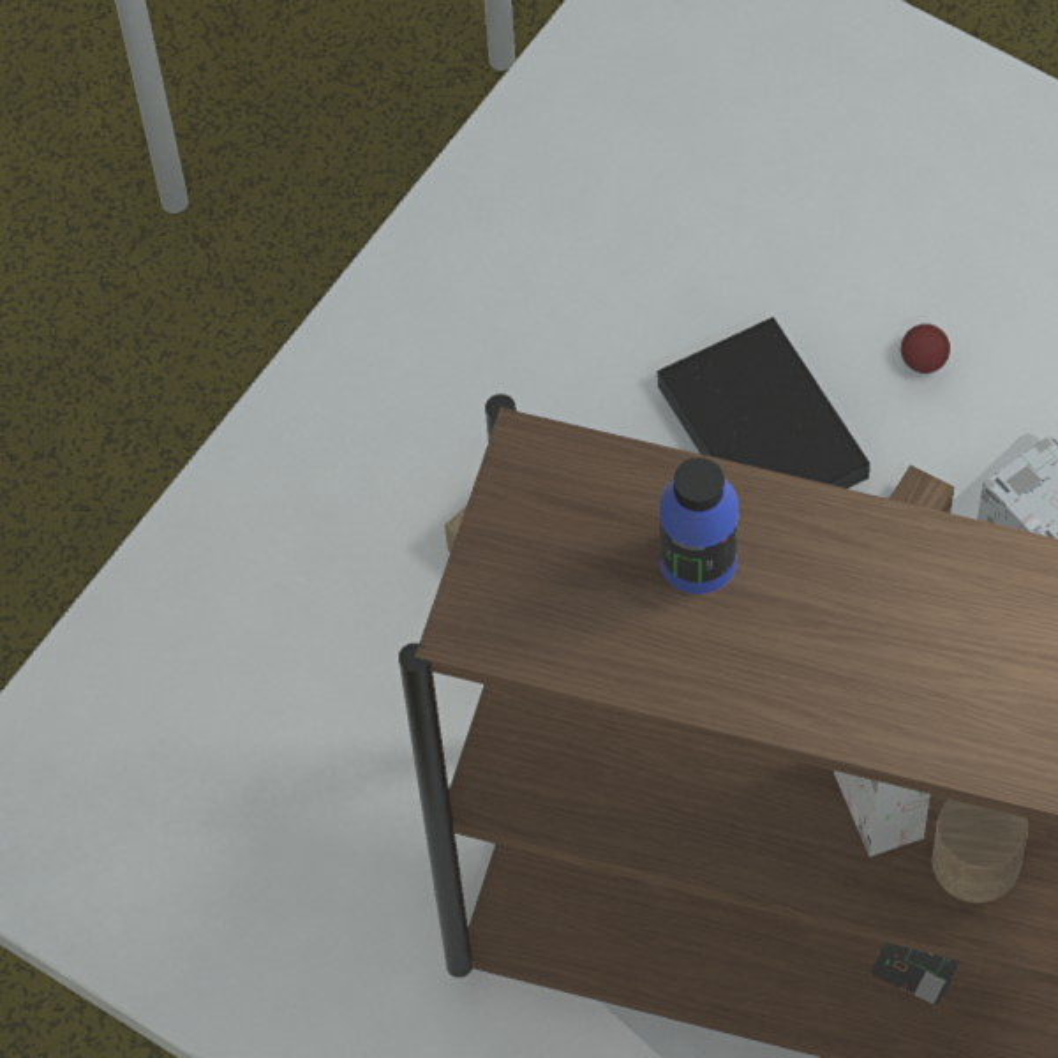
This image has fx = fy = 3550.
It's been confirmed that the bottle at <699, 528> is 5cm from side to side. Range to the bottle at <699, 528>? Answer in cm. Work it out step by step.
Real size ≈ 5.0 cm (your figure)
Endpoints: (660, 525), (736, 525)
Apparent size = 736 - 660 = 76 px
Distance from the camera = focal length · real size / apparent size = 3550 · 5.0 / 76 = 233.6 cm
